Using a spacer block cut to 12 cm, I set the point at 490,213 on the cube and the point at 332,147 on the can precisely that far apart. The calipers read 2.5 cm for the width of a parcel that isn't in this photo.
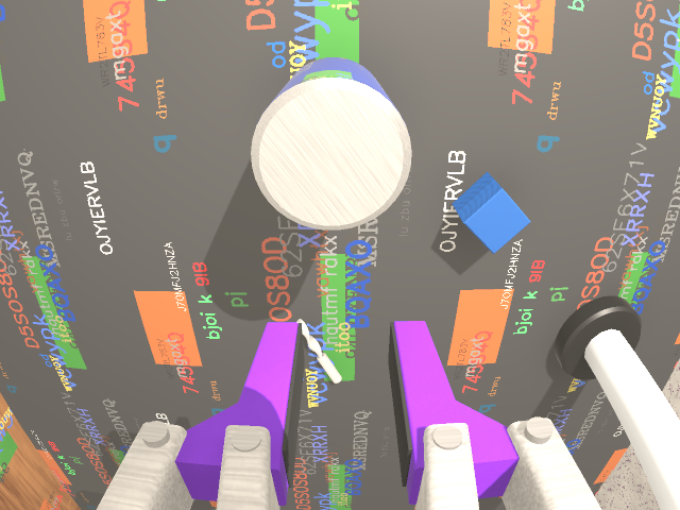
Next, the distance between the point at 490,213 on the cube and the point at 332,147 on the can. The stated value is 12 cm.
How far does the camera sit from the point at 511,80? The depth is 21.8 cm.
